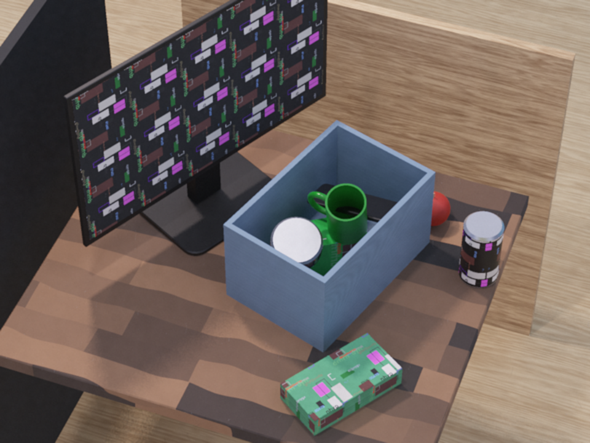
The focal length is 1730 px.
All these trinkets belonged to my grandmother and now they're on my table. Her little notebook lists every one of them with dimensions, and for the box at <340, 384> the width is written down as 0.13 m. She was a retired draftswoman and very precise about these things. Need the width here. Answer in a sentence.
The width of the box at <340, 384> is 0.13 m.
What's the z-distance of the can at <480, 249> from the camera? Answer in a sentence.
The can at <480, 249> sits 3.79 m from the camera.
